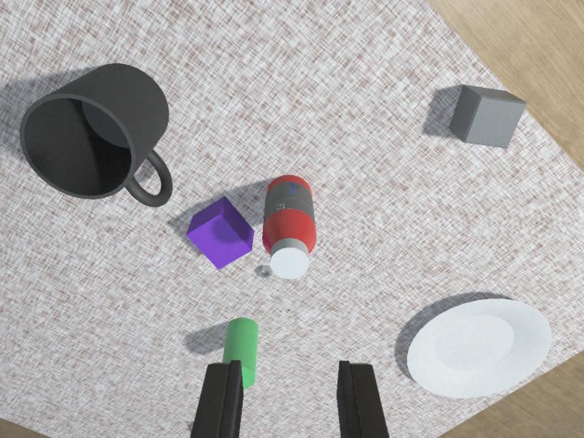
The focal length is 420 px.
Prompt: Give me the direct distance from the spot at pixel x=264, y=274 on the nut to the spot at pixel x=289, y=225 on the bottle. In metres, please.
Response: 0.144

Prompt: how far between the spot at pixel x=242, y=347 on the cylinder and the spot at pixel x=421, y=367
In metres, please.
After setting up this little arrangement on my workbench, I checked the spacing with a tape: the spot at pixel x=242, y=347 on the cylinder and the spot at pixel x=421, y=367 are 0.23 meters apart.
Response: 0.23

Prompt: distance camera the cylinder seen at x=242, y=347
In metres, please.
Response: 0.464

